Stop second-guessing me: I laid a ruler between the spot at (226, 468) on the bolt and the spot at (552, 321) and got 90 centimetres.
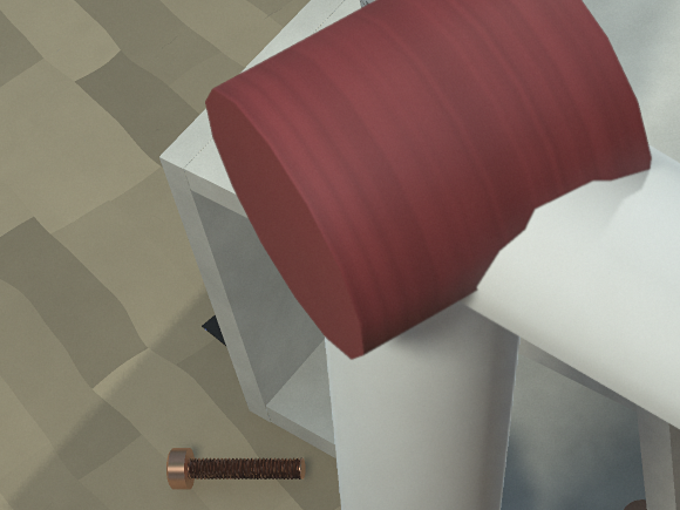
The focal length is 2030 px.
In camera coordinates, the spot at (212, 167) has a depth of 135 centimetres.
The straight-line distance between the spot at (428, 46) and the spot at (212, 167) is 72 centimetres.
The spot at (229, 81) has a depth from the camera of 65 centimetres.
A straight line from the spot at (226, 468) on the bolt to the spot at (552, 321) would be 90 centimetres long.
